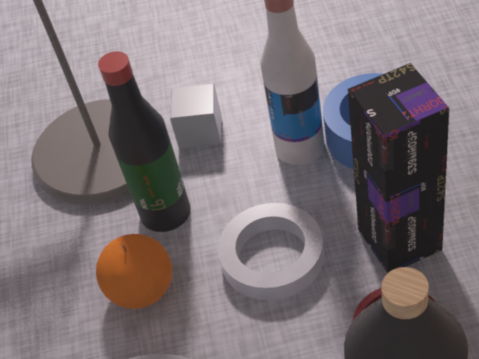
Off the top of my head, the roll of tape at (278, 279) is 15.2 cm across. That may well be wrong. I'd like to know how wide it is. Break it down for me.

Depth ≈ 96.7 cm
Opposite edges: (221, 262), (322, 240)
Apparent size = √((322 − 221)² + (262 − 240)²) = 103 px
Focal length ≈ 900 px
Physical size = depth × apparent size ÷ focal length = 96.7 × 103 ÷ 900 = 11.1 cm
